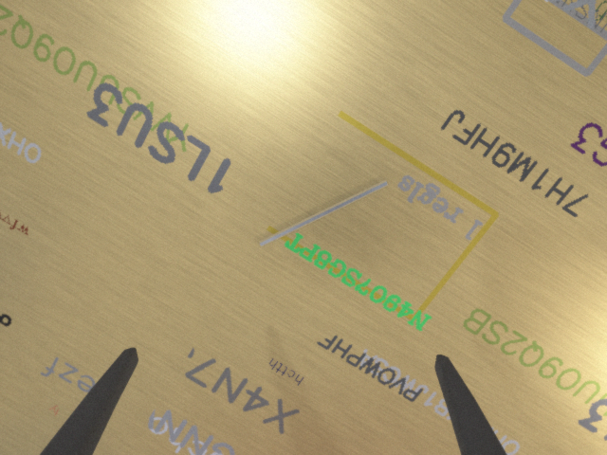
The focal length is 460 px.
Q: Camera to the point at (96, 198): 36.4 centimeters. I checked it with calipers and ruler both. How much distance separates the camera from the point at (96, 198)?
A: 36.4 centimeters
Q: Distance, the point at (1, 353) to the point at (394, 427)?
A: 35.4 centimeters
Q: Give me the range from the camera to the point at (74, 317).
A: 39.5 centimeters
